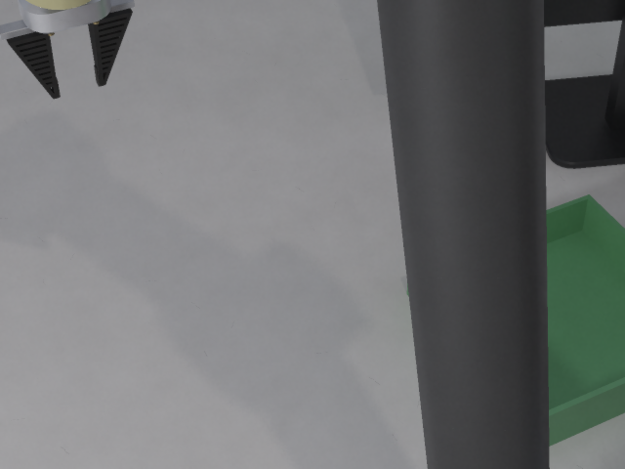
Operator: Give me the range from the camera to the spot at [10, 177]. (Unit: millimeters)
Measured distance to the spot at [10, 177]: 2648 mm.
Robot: 2648
